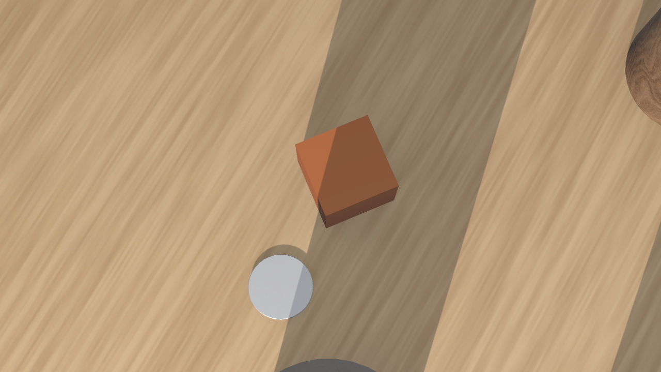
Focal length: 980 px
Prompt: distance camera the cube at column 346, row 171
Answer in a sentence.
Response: It's about 36.7 cm away.

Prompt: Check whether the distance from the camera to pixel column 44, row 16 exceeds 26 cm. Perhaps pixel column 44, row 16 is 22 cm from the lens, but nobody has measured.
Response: yep

